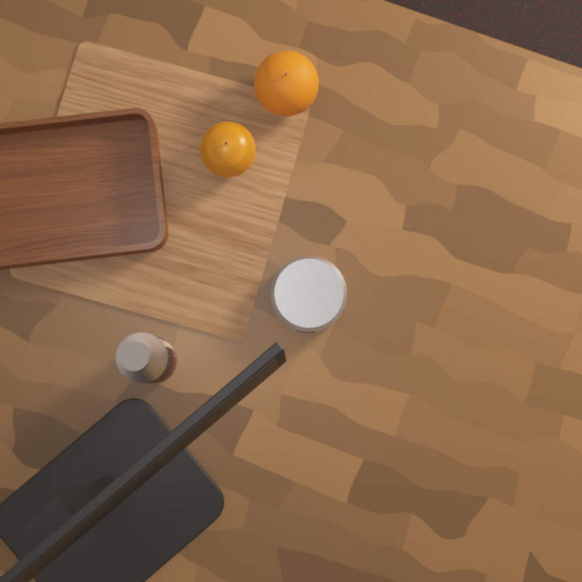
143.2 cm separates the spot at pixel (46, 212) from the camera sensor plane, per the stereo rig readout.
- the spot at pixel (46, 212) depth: 143.2 cm
